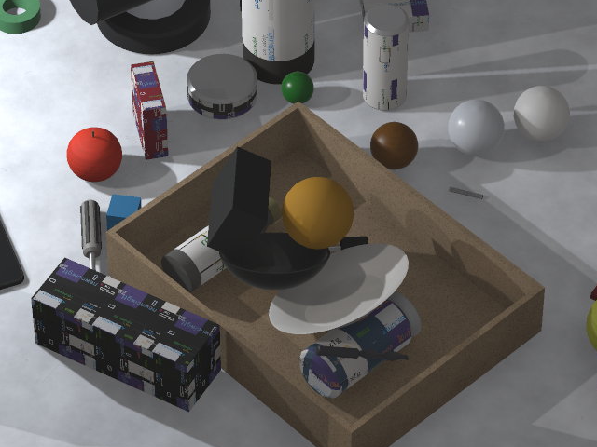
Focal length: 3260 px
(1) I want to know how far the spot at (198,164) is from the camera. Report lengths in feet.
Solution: 12.7
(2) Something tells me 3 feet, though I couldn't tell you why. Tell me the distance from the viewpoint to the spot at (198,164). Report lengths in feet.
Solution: 12.7
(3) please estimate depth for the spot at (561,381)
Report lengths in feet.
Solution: 11.9
